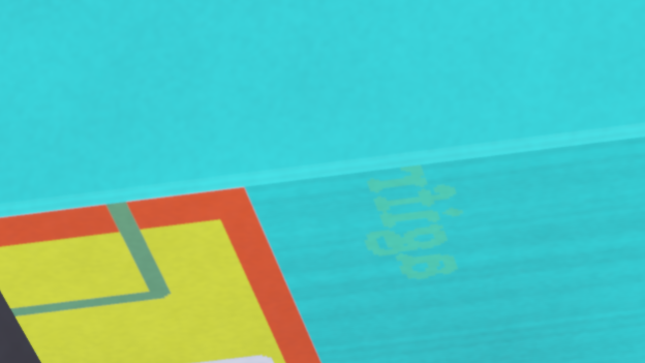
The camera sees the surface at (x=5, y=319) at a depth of 70.1 centimeters.
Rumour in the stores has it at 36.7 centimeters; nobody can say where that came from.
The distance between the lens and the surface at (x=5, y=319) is 70.1 centimeters.
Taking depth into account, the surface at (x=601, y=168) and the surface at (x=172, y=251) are 3.6 centimeters apart.
